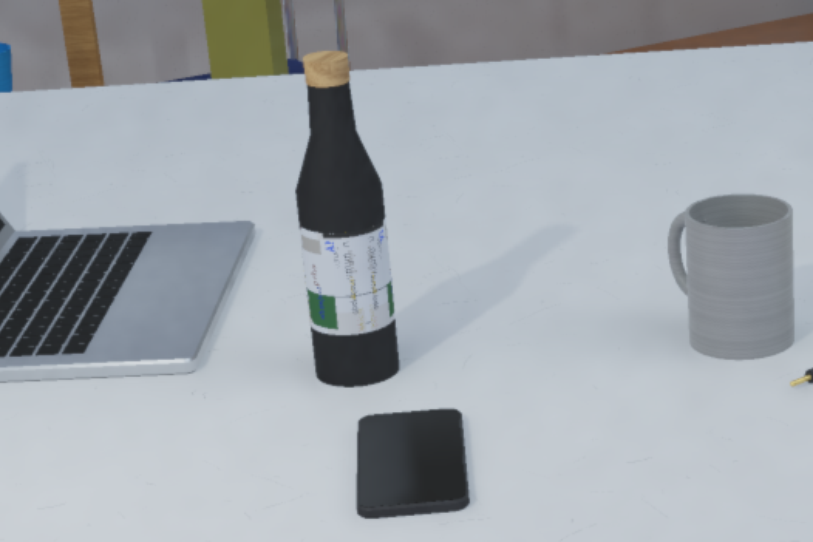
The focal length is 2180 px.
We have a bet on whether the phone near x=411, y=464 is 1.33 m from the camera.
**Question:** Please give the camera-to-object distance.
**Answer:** 1.4 m

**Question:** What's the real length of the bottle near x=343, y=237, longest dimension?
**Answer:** 0.24 m

